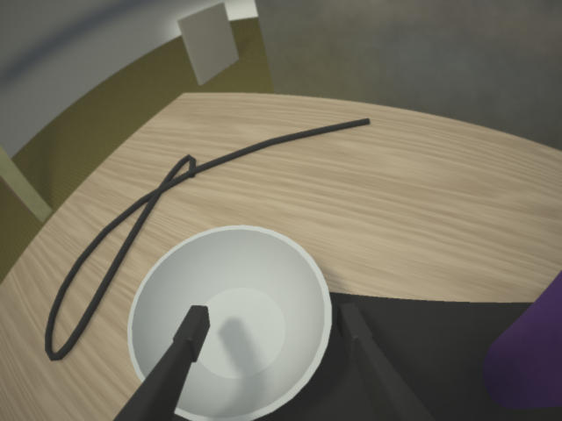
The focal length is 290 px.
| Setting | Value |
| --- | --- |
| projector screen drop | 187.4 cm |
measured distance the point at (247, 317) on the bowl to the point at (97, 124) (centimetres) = 285.4
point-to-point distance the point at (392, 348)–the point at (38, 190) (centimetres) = 254.9
